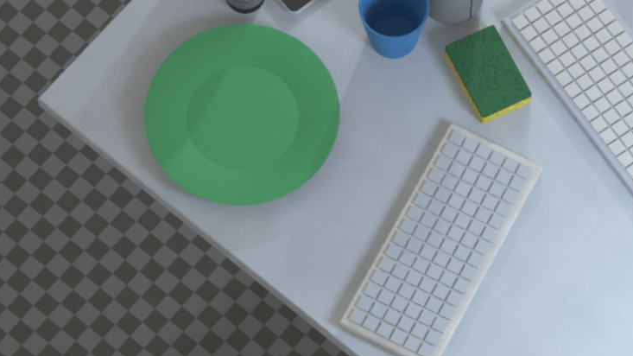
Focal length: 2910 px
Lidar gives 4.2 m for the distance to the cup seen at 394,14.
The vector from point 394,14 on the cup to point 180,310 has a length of 0.87 m.
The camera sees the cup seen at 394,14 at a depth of 4.2 m.
